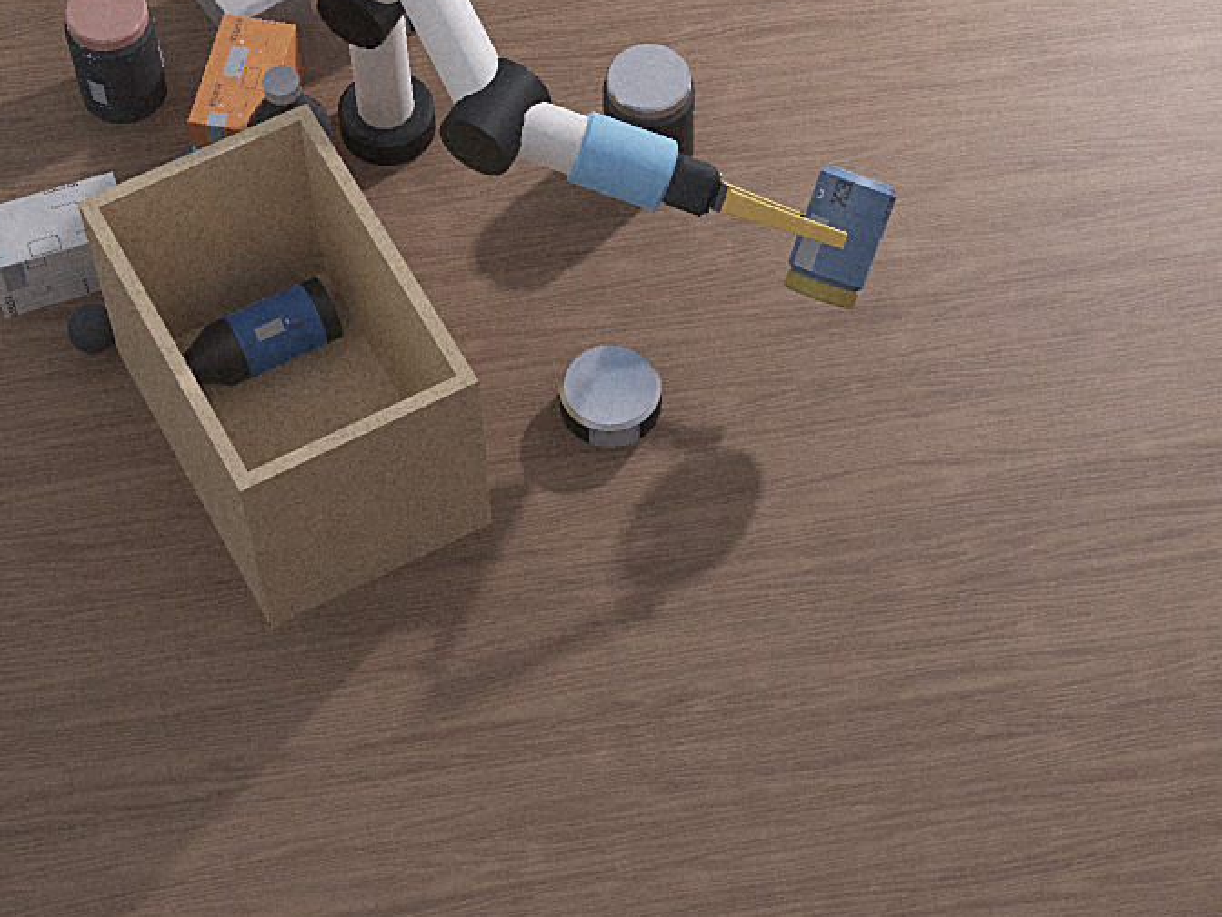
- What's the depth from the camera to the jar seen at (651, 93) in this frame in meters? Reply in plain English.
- I'd say 2.71 m.
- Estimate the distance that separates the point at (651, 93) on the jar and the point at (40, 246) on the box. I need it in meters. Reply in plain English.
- ~0.53 m
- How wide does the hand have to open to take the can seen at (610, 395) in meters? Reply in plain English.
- My estimate is 0.08 m.
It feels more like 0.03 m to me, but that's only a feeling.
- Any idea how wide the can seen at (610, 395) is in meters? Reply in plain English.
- 0.08 m wide.
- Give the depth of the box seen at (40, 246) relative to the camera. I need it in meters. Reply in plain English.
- 2.66 m.
